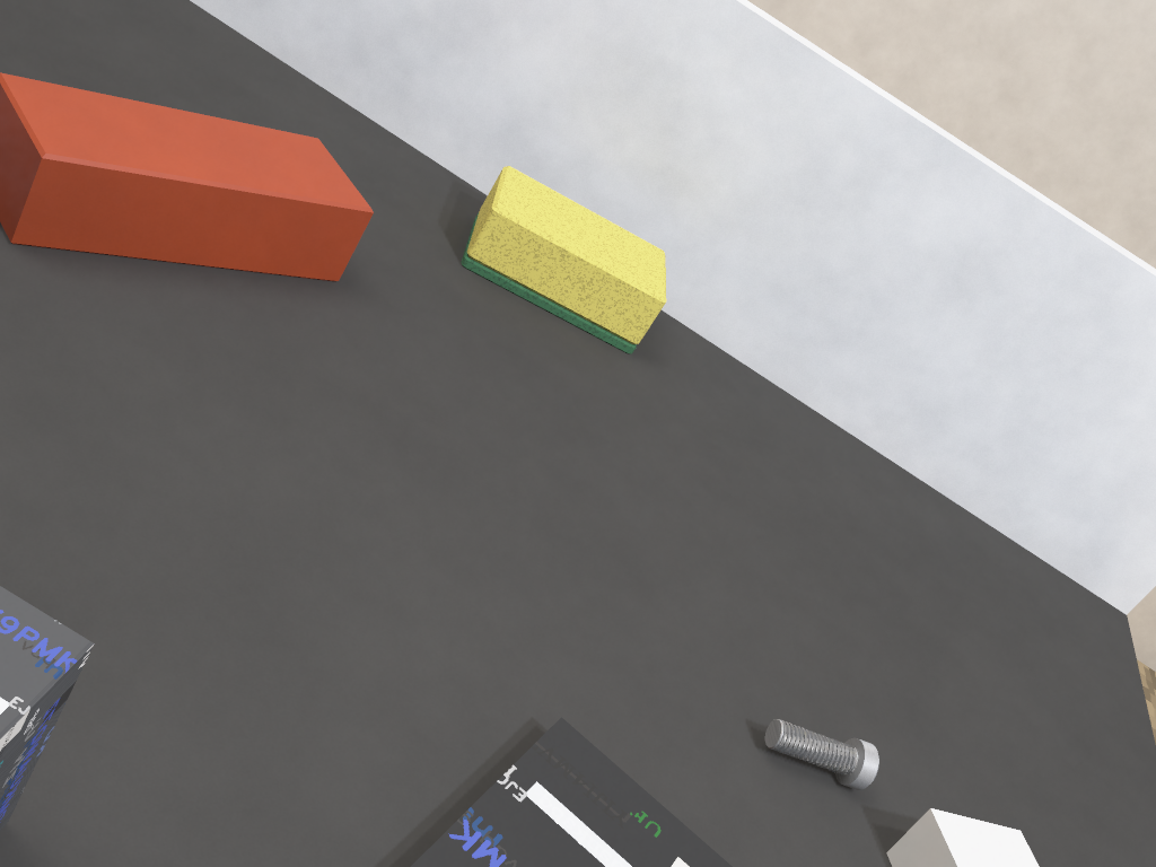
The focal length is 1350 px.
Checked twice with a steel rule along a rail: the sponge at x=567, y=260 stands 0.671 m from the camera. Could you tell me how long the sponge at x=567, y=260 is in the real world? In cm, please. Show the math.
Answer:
Depth ≈ 67.1 cm (from the question)
Endpoints: (479, 212), (659, 311)
Size in pixels = √((659 − 479)² + (311 − 212)²) = 205 px
Actual size = depth × size in pixels ÷ focal length = 67.1 × 205 ÷ 1350 = 10.2 cm
